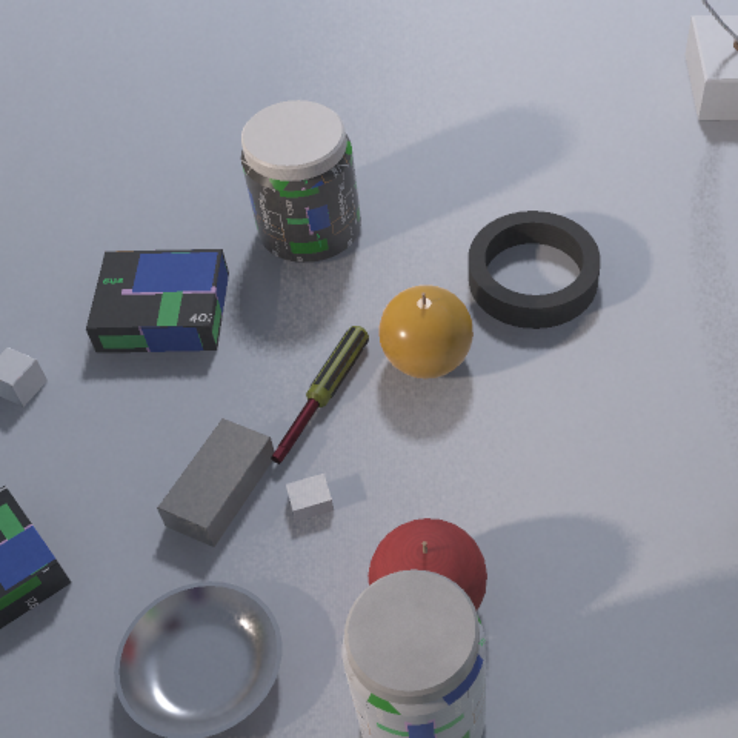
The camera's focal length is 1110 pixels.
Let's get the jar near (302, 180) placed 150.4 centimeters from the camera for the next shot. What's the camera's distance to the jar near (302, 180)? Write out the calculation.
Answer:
Actual size ≈ 12.1 cm
Edge pixels: (287, 102), (314, 260)
Size in the image = √((314 - 287)² + (260 - 102)²) = 160 px
Depth = focal length · actual size / size in the image = 1110 · 12.1 / 160 = 83.9 cm
